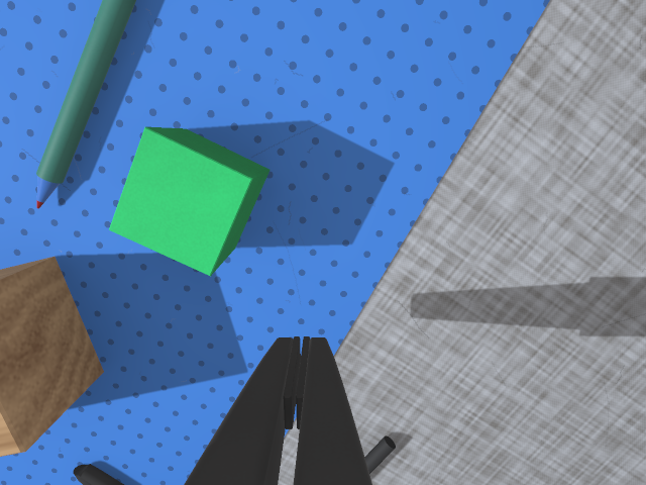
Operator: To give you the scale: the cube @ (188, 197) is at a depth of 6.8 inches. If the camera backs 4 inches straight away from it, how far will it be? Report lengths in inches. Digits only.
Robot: 10.8
